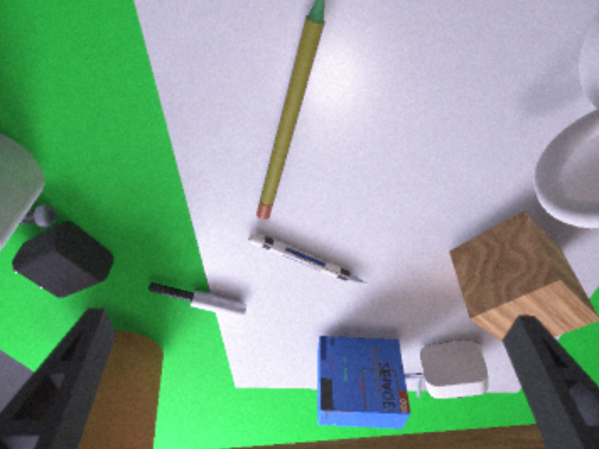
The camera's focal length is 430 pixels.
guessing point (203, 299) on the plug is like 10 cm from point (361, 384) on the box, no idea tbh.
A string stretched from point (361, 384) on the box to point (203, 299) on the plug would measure 13 cm.
